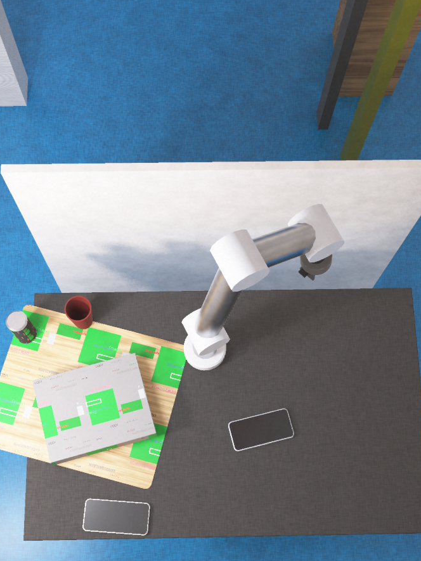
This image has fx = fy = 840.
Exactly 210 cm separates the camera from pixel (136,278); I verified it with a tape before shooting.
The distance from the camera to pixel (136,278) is 210 cm.
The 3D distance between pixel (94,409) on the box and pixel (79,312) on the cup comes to 21 cm.
